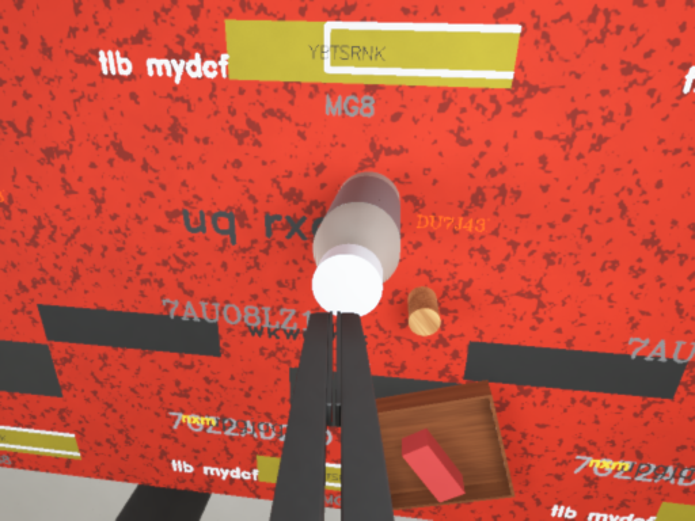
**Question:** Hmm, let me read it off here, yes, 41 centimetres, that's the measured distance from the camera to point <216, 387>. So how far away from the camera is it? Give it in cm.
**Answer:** Depth: 41 centimetres.

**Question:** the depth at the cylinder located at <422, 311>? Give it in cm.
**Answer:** 31.3 centimetres.

